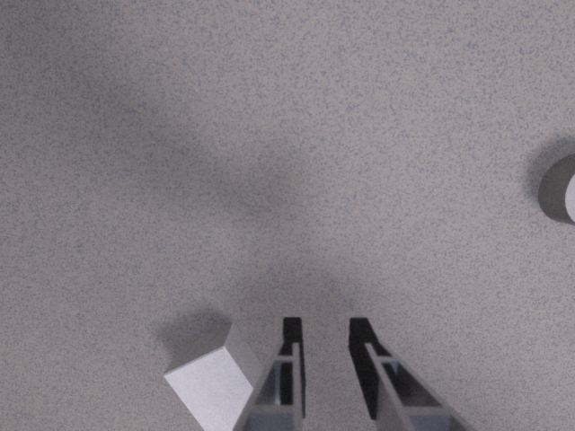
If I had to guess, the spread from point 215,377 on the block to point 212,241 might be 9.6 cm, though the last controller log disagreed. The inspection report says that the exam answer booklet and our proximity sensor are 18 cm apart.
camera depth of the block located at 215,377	18.8 cm
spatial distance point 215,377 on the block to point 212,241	10 cm
